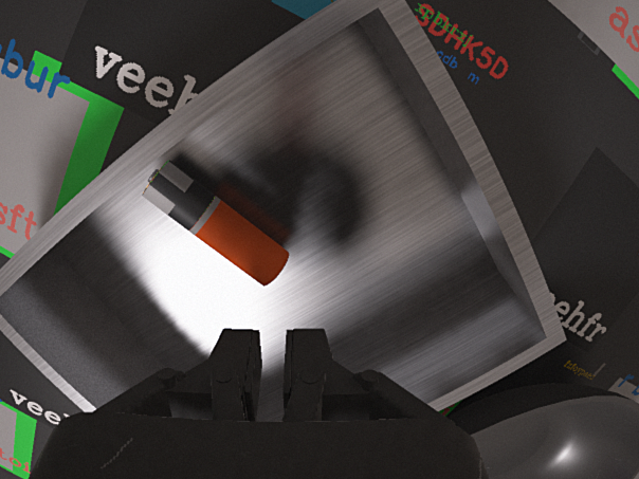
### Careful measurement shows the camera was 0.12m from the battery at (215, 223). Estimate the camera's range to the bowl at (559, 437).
0.184m

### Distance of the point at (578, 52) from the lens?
0.115m

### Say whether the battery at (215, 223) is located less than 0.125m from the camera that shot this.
yes

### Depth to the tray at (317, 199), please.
0.131m

